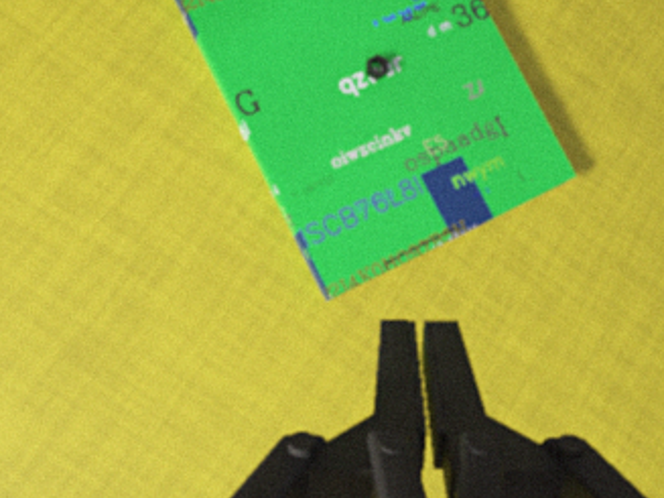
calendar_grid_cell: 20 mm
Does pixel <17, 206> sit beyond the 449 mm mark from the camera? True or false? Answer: false
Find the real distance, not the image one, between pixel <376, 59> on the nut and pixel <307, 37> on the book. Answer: 32 mm
